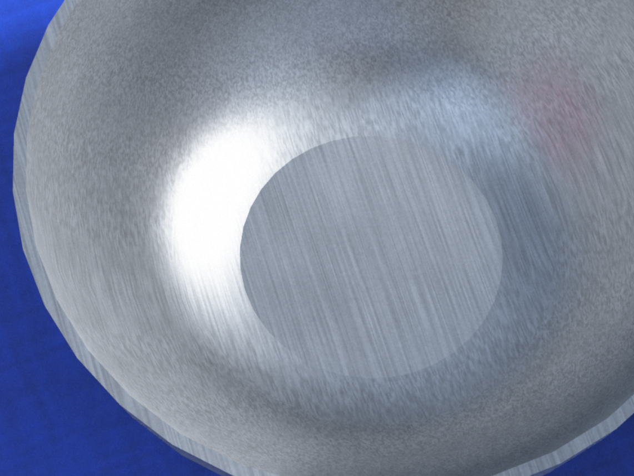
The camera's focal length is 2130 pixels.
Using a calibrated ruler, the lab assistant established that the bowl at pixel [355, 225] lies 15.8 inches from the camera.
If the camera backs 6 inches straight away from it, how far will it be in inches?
It works out to 21.8 inches.
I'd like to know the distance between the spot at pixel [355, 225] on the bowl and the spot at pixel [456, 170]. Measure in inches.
The distance from the spot at pixel [355, 225] on the bowl to the spot at pixel [456, 170] is 0.9 inches.
